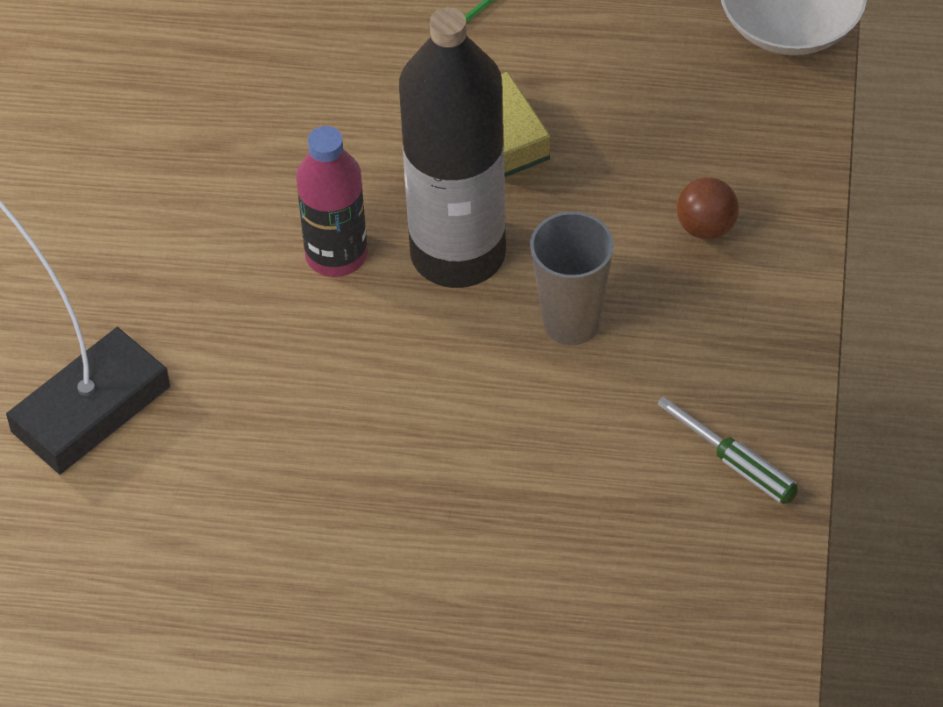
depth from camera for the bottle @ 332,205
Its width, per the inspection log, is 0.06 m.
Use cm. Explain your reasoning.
Actual size ~ 6.0 cm (as stated)
Endpoints: (299, 204), (362, 198)
Apparent size = sqrt((362 - 299)**2 + (204 - 198)**2) = 63 px
Focal length ~ 2990 px
Depth = focal length * actual size / apparent size = 2990 * 6.0 / 63 = 284.8 cm
